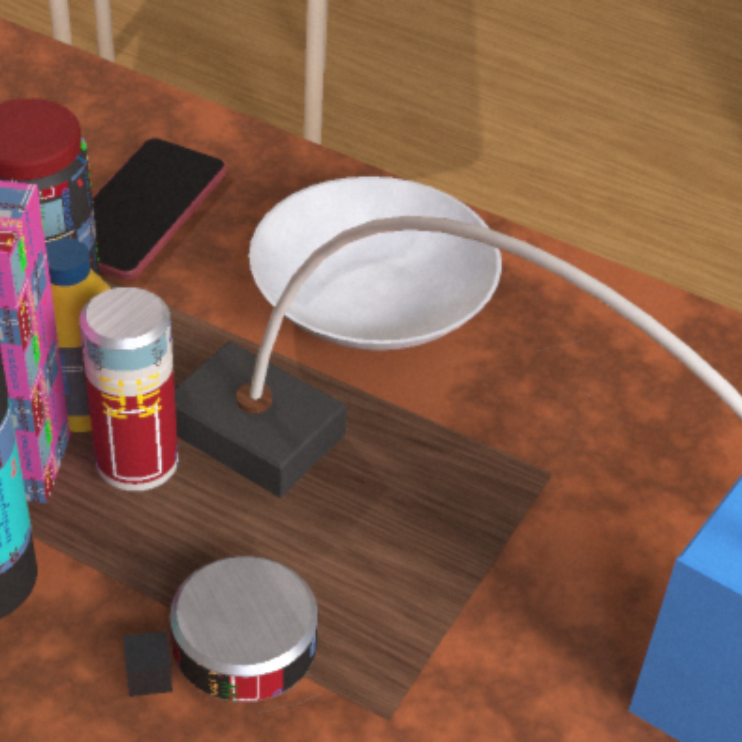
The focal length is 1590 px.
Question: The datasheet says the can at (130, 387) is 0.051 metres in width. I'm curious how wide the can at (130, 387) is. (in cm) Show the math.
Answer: Physical span: about 5.1 cm (from the question)
Answer: 5.1 cm
